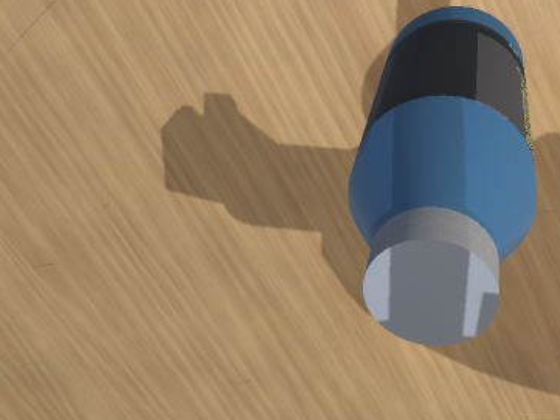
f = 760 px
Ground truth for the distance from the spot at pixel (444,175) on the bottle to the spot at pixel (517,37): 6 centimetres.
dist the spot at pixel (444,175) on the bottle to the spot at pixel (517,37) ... 6 centimetres
